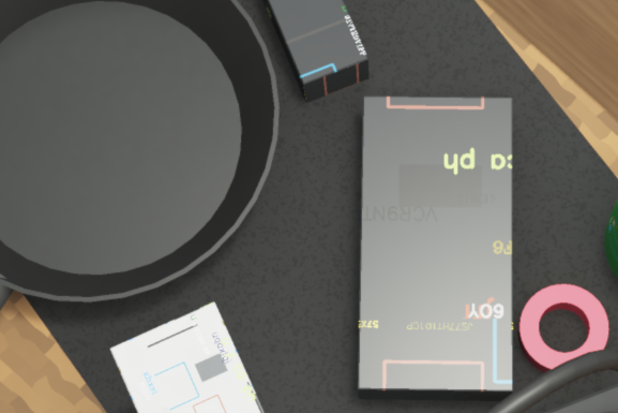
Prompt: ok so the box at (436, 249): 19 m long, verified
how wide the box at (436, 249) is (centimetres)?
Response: Roughly 9.4 centimetres.

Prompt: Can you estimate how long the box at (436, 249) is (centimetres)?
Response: I think there's been a mix-up: it looks like 19.1 centimetres, not 19 m.

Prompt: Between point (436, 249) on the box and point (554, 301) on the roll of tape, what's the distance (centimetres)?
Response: ~8.1 centimetres

